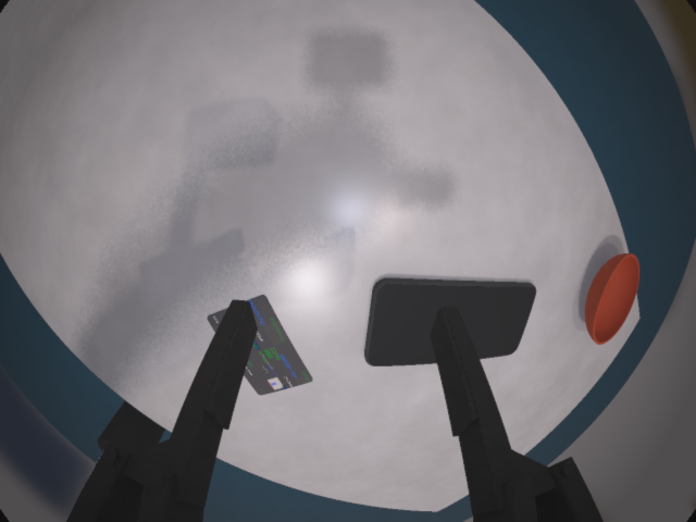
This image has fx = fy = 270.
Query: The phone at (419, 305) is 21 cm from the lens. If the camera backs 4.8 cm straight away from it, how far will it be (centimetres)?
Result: 25.8
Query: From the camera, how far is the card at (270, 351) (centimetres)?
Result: 22
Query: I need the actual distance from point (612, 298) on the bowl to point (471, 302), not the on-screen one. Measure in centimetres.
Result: 27.6
